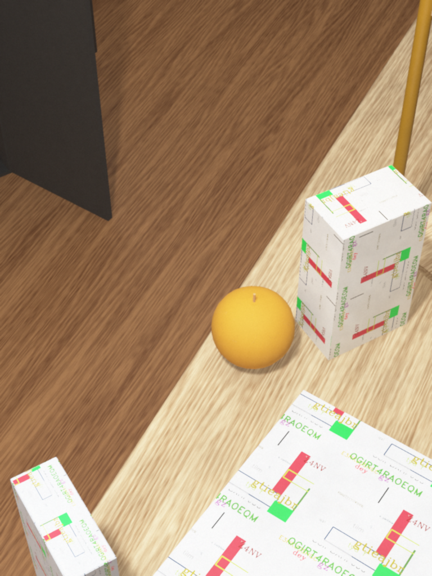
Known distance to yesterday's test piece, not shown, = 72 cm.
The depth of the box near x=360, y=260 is 93.3 cm.
